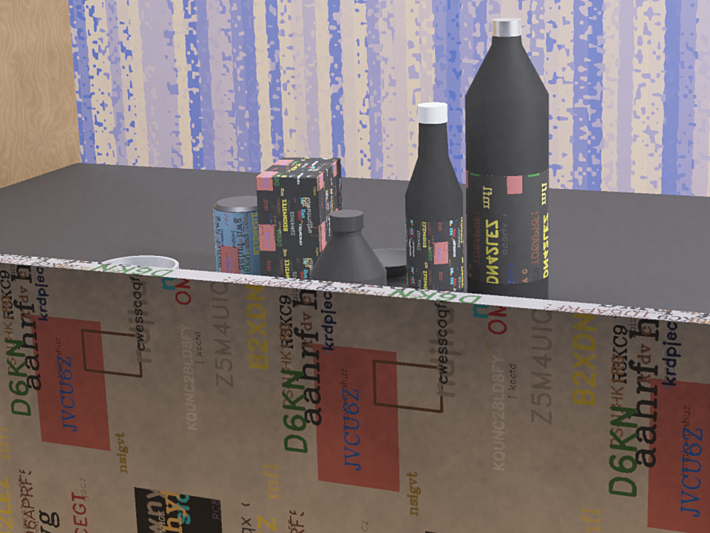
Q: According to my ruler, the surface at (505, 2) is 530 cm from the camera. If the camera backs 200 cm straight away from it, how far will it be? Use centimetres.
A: That comes to 730 cm.
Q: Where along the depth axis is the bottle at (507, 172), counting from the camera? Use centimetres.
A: The range from the camera to the bottle at (507, 172) is 208.9 cm.
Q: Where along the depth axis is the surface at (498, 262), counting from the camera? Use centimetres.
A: Relative to the camera, the surface at (498, 262) sits at a depth of 212.7 cm.
